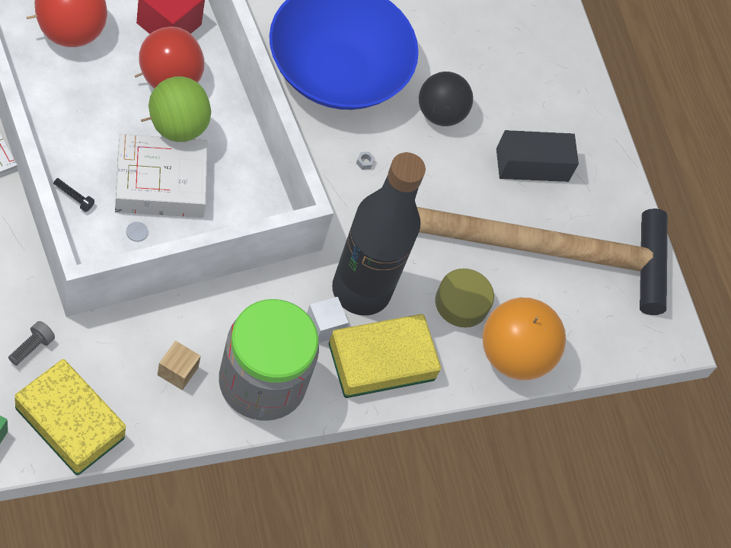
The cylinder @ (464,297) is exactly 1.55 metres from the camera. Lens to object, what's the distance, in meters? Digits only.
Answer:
1.55
